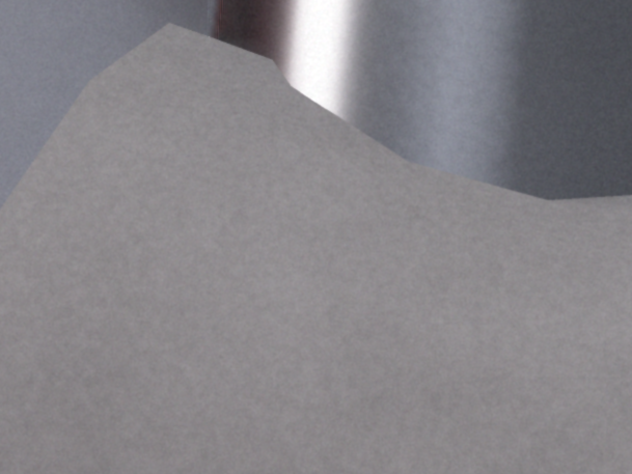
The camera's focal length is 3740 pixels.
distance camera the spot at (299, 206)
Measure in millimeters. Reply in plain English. The z-distance from the camera to the spot at (299, 206) is 319 millimetres.
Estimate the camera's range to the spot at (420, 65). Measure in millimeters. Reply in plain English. The spot at (420, 65) sits 329 millimetres from the camera.
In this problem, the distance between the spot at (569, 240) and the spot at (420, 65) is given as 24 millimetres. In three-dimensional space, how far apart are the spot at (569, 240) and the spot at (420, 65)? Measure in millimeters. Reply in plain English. The segment joining the spot at (569, 240) and the spot at (420, 65) has a length of 24 millimetres.
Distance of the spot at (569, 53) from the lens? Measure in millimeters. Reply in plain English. The distance from the camera to the spot at (569, 53) is 348 millimetres.
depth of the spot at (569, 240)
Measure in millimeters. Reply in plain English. Seen from the camera, the spot at (569, 240) lies at a depth of 335 millimetres.
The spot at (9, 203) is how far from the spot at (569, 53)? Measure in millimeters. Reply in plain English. The 3D distance between the spot at (569, 53) and the spot at (9, 203) comes to 54 millimetres.
